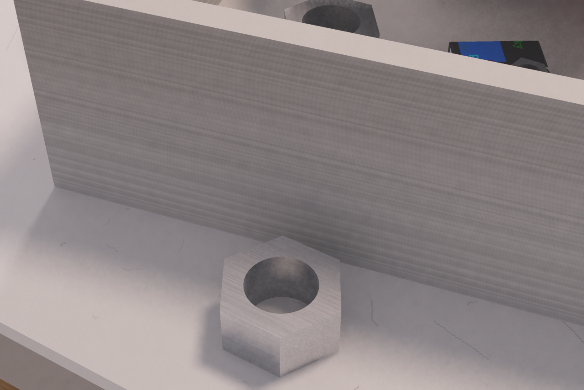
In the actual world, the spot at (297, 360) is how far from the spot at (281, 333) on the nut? About 13 mm, straight-line.
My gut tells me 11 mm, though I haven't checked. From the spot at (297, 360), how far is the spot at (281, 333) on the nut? About 13 mm apart.
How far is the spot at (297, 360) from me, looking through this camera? Close to 267 mm.
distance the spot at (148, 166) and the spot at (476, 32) I get 150 mm.
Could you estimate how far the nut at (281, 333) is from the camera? Roughly 258 mm from the viewpoint.
